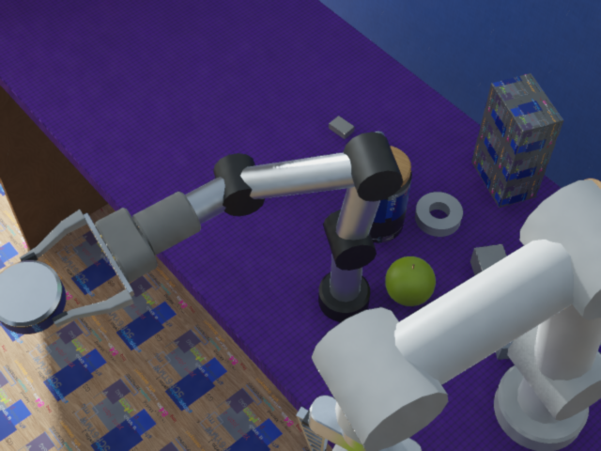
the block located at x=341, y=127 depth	145.7cm
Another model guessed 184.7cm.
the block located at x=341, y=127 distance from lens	145.7cm
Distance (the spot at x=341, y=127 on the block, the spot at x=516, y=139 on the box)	30.8cm
